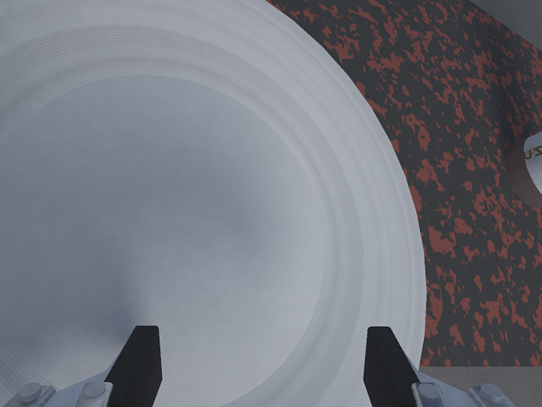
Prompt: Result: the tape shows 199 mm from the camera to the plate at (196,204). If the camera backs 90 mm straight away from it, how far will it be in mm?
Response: 289 mm.

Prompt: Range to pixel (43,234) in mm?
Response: About 160 mm.

